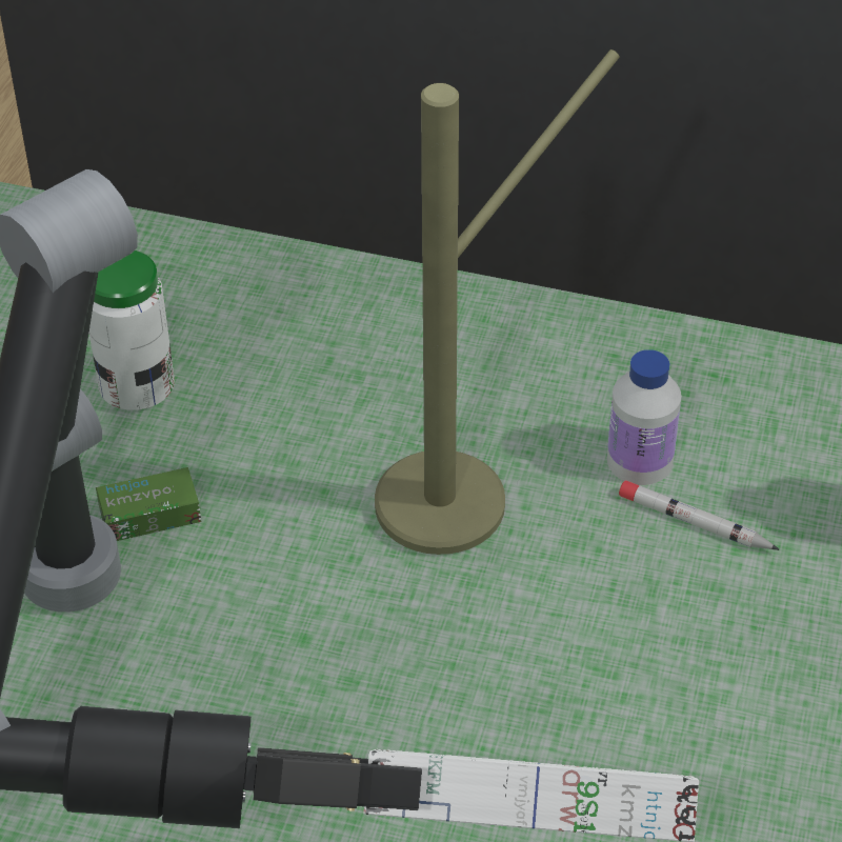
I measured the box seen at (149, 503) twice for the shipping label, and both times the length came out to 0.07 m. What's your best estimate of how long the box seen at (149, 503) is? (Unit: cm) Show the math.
True span ≈ 7.0 cm (your figure)
Answer: 7.0 cm
